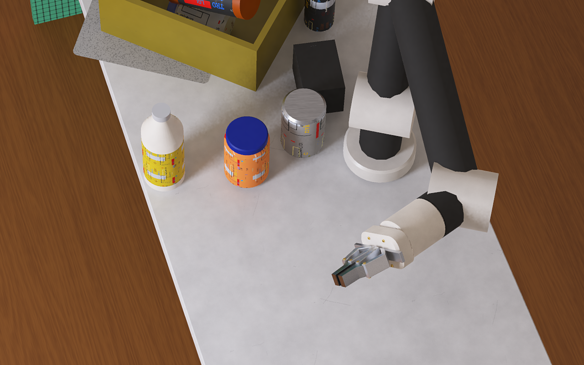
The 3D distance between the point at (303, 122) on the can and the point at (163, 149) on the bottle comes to 0.24 m.
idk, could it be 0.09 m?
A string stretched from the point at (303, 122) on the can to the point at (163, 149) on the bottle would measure 0.24 m.
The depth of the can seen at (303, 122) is 3.49 m.
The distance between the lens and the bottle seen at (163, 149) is 3.43 m.
